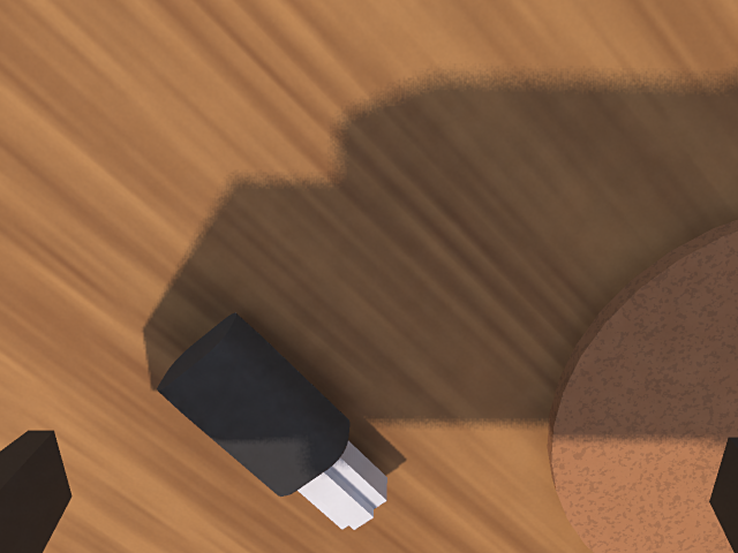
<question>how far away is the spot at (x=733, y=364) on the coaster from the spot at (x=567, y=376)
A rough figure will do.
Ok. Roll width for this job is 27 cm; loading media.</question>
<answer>Around 3 cm.</answer>
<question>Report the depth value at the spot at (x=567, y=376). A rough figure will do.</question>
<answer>12 cm, roughly.</answer>
